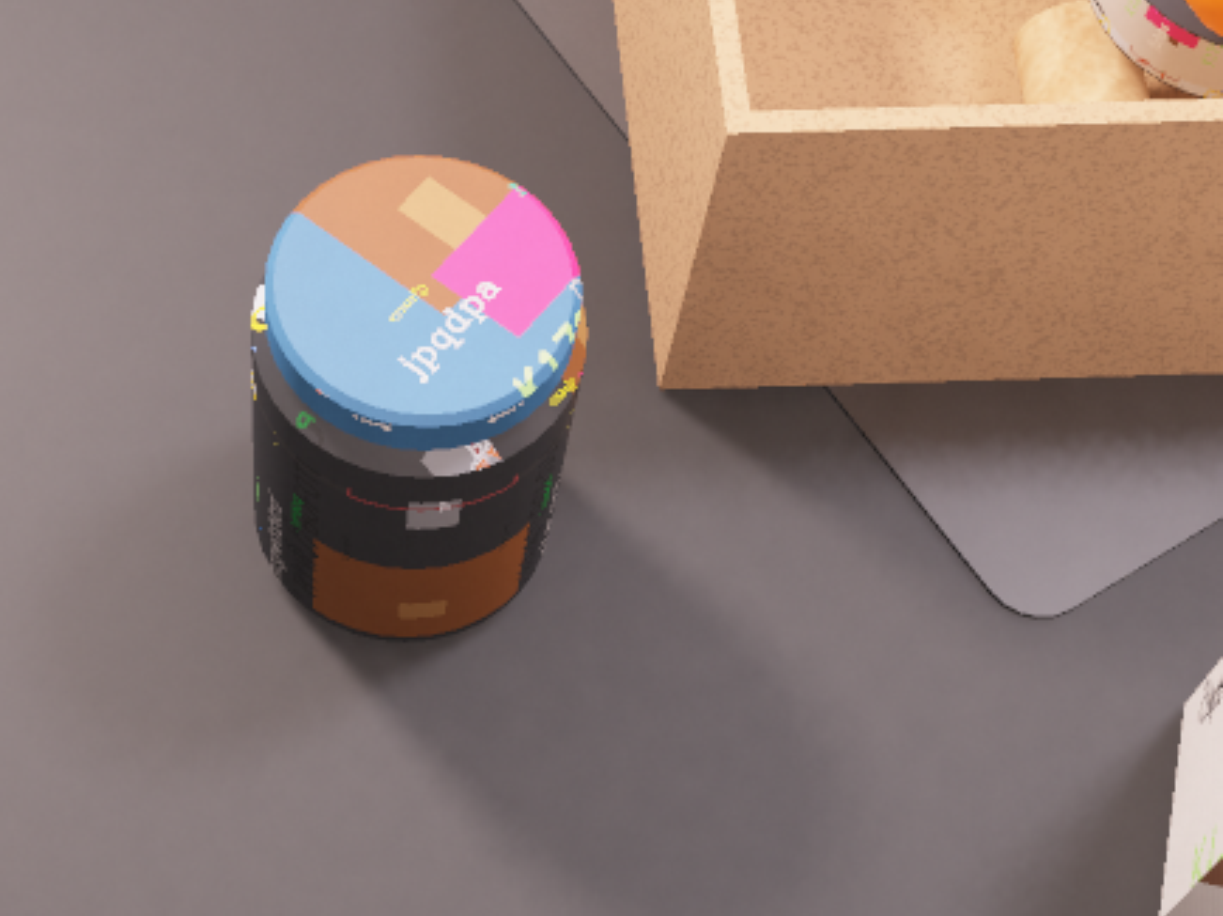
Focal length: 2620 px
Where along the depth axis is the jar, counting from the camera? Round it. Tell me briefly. I'd say 23 in.
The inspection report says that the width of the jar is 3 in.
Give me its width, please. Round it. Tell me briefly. Using the given value, 3 in.
